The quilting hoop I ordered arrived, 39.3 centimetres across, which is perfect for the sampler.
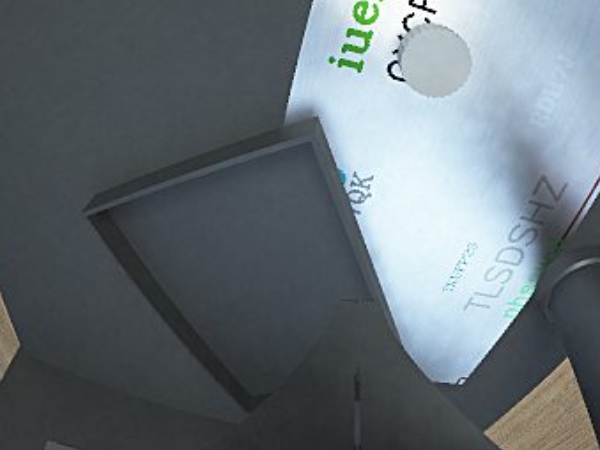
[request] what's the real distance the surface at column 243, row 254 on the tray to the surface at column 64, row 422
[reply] 38.9 centimetres.
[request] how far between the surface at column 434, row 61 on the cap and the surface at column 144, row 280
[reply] 30 centimetres.
